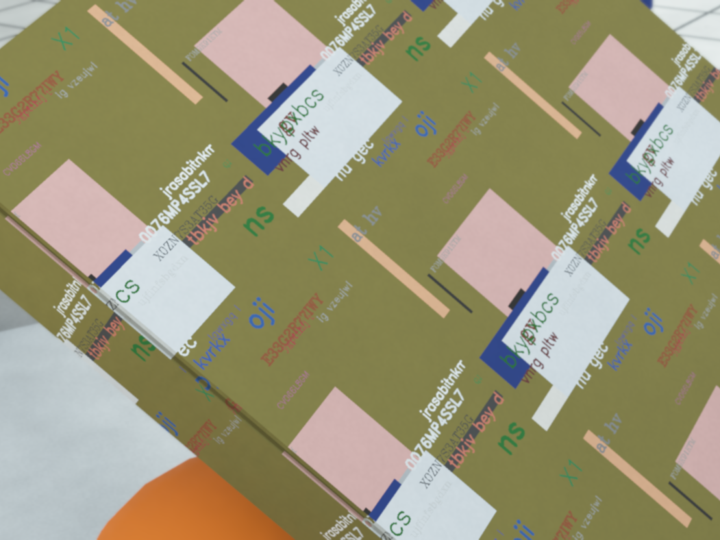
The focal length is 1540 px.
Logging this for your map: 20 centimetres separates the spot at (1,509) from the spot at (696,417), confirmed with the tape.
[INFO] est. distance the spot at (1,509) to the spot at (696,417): 20 centimetres
